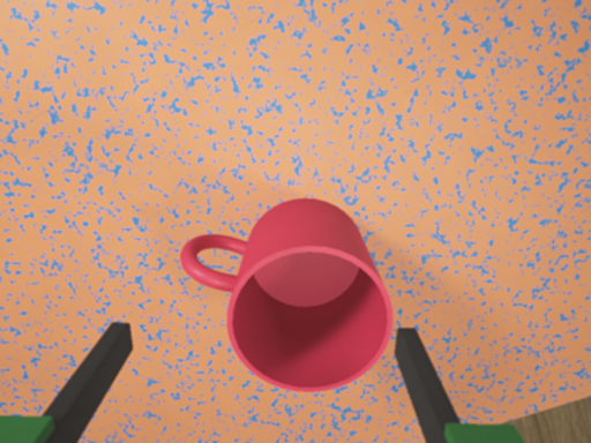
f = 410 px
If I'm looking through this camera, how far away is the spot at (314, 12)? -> 25.9 cm
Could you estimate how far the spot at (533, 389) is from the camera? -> 34.9 cm
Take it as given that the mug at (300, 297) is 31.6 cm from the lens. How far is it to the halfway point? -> 15.8 cm
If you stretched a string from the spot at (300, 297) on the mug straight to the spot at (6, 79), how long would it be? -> 25.1 cm
